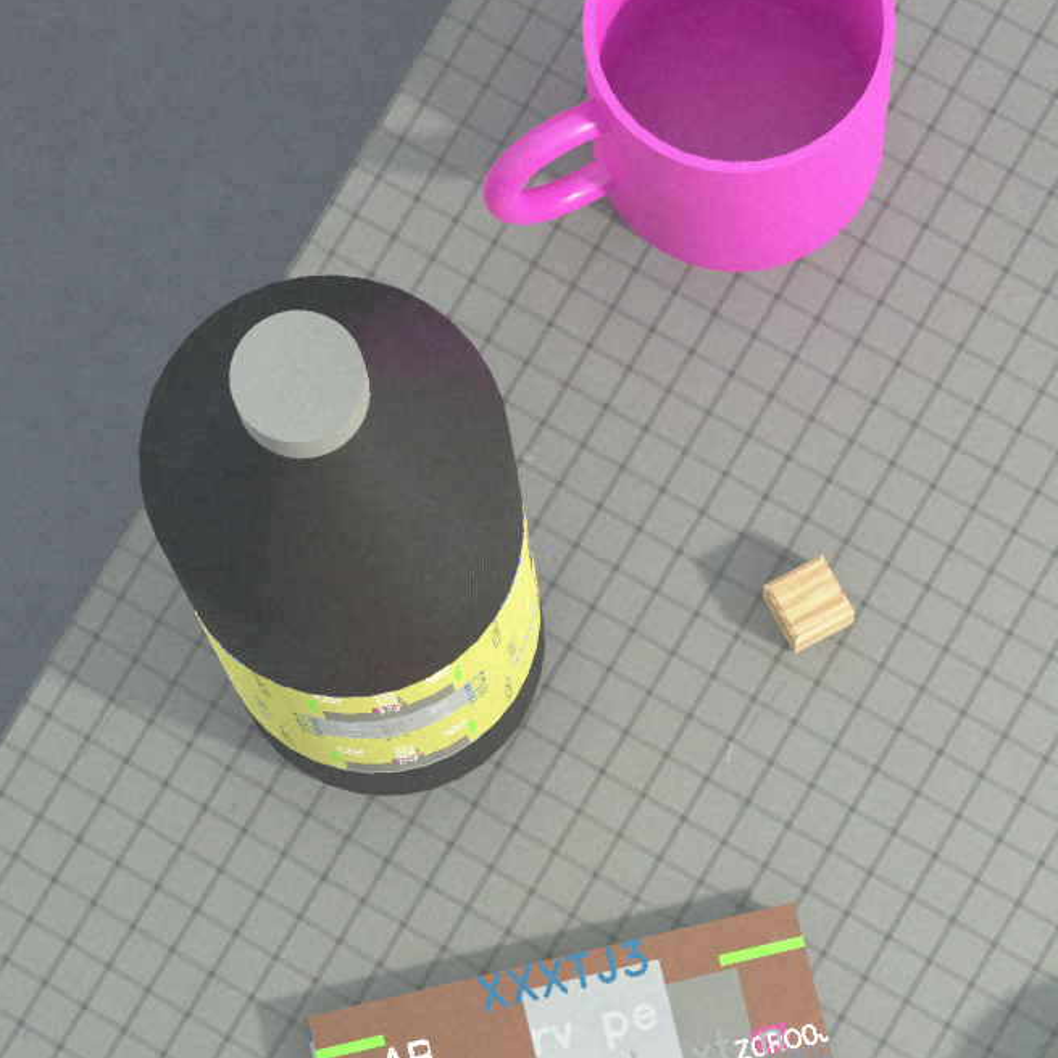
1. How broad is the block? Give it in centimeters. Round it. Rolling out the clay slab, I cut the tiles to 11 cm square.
2 cm
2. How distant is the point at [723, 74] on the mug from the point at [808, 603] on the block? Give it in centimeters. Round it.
16 cm
